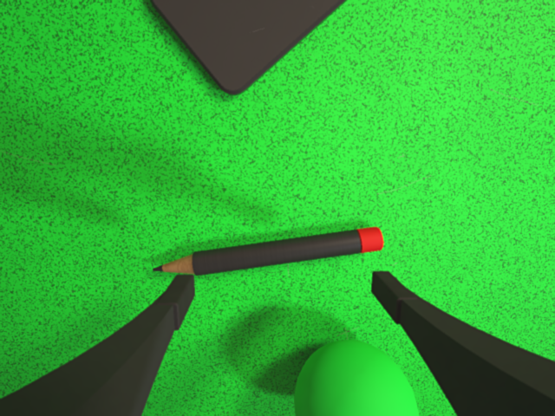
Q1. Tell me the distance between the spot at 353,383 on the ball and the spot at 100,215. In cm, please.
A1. It comes to 18.2 cm.

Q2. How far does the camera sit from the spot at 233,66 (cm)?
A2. Estimated at 16.5 cm.

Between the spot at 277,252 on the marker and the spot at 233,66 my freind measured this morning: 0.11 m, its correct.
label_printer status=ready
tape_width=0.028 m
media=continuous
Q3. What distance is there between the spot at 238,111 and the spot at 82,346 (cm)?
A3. Straight line: 19.5 cm.

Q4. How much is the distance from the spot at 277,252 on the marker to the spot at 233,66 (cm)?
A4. It's 11 cm.

